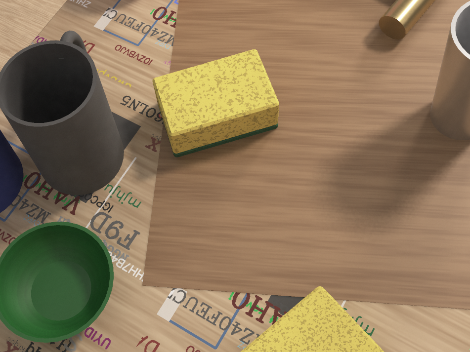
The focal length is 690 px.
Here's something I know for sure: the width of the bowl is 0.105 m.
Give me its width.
0.105 m.
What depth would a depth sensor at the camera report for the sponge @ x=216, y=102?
0.63 m.
